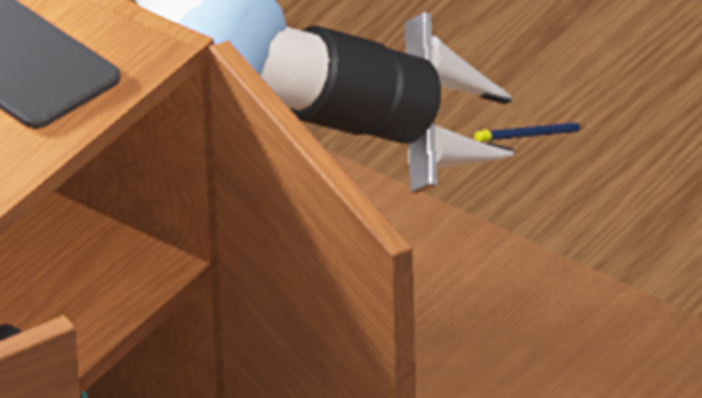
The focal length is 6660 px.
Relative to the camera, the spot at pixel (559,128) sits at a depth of 14.7 ft.
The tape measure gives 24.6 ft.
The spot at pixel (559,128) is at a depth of 24.6 ft.
